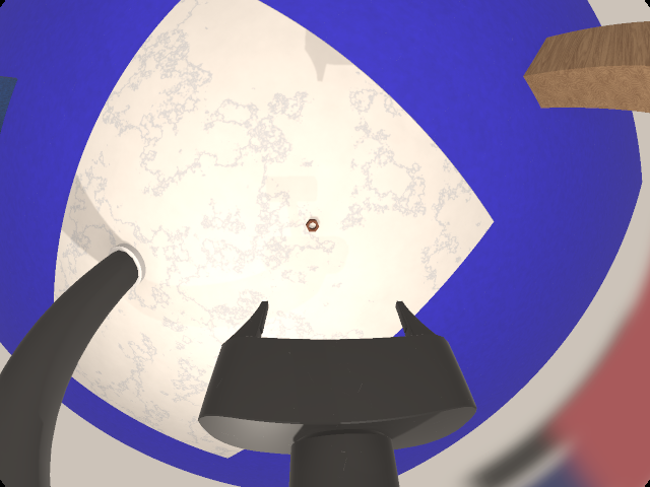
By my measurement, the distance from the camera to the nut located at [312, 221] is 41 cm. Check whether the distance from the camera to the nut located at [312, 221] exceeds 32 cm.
Yes
